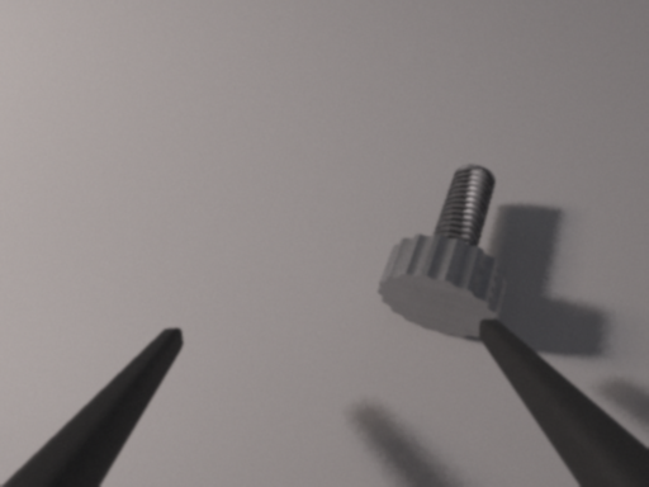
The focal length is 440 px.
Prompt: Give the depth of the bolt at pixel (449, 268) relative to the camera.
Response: I'd estimate 0.128 metres.

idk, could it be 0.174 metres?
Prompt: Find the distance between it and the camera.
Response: The depth is 0.128 metres.

